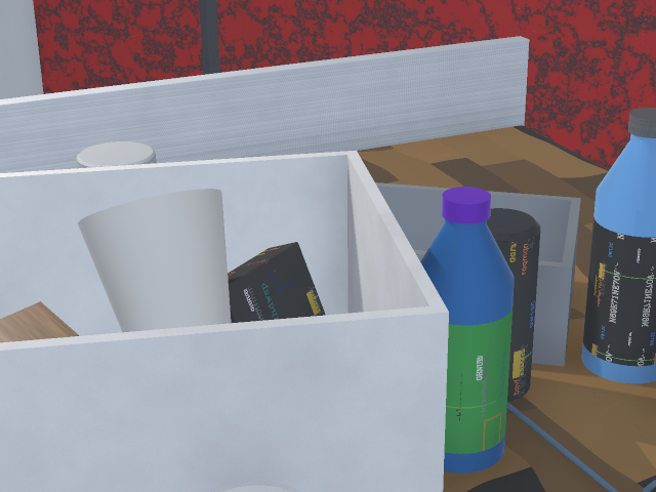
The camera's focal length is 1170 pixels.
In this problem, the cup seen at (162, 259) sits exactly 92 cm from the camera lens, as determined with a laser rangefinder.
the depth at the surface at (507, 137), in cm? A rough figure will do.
192 cm

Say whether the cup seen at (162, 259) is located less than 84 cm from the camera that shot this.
no

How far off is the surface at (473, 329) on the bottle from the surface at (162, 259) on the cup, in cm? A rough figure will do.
27 cm

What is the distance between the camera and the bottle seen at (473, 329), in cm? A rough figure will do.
99 cm

